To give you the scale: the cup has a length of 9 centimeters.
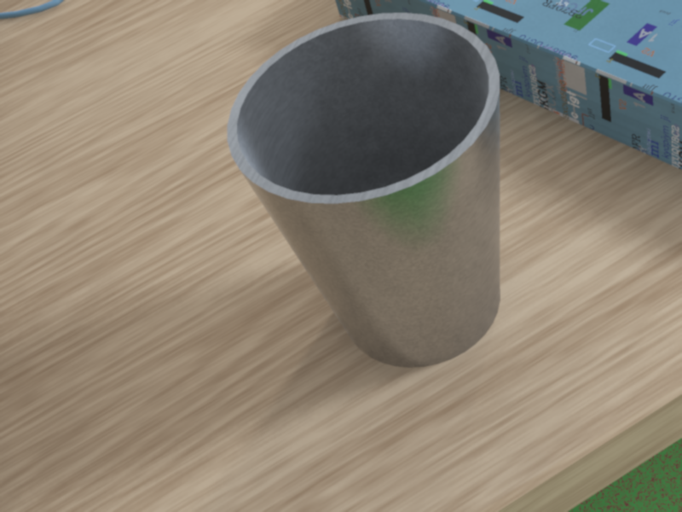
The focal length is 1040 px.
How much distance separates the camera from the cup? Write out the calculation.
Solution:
Physical size: about 9.0 cm (as stated)
Edge pixels: (362, 16), (365, 353)
Size in pixels = sqrt((365 - 362)^2 + (353 - 16)^2) = 337 px
Depth = focal length * physical size / size in pixels = 1040 * 9.0 / 337 = 27.8 cm
